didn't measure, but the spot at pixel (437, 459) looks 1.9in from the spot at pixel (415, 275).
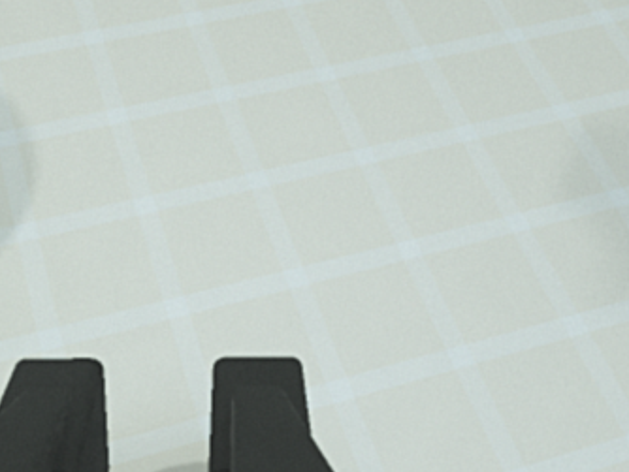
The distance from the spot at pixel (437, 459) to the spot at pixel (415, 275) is 2.5in.
